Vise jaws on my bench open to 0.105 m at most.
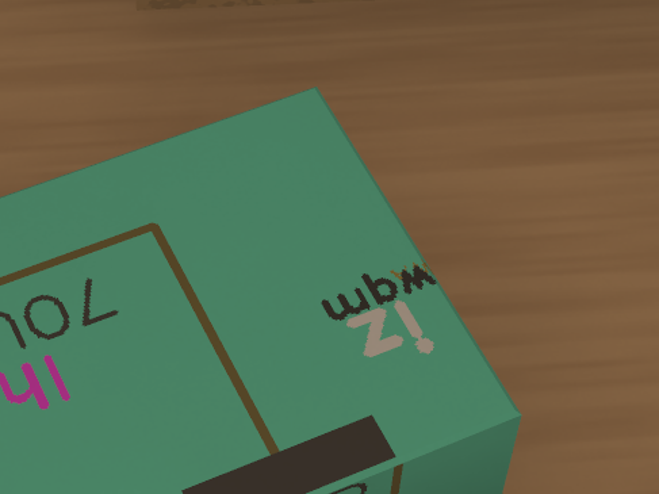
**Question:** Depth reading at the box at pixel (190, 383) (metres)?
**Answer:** 0.281 m

